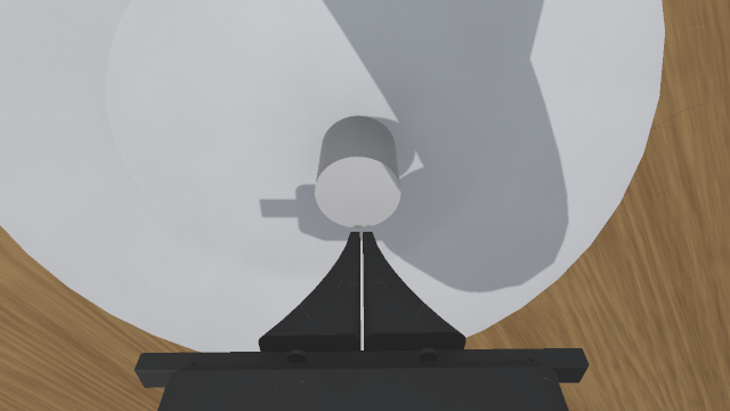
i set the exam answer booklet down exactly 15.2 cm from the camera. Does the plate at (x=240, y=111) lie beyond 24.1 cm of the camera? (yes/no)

no

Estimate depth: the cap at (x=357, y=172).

14.9 cm

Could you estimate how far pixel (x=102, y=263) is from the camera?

20 cm

